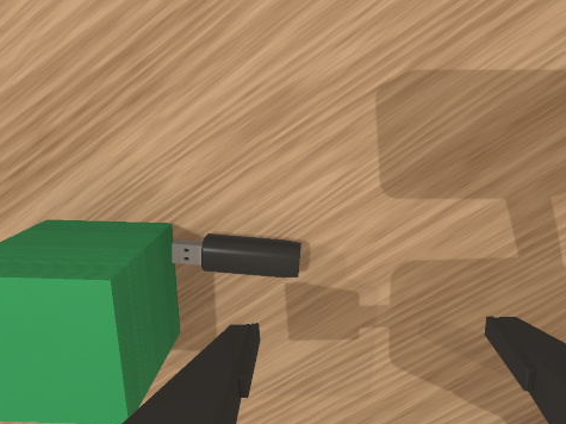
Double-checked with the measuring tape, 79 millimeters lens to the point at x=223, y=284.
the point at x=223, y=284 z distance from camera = 79 millimeters
